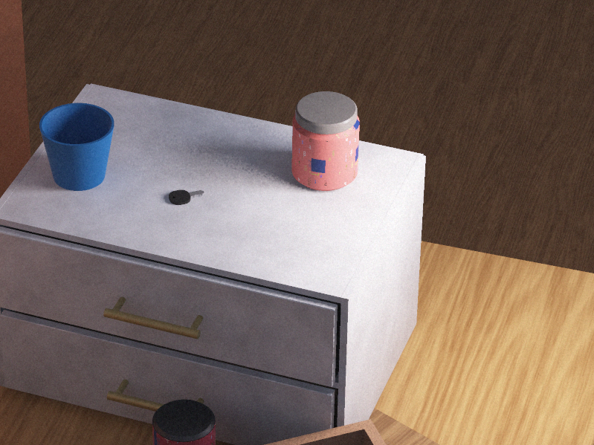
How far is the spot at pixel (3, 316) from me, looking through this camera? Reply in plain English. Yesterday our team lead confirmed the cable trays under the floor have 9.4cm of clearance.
Maybe 307cm.
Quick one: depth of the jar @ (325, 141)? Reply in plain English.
Looks like 300cm.
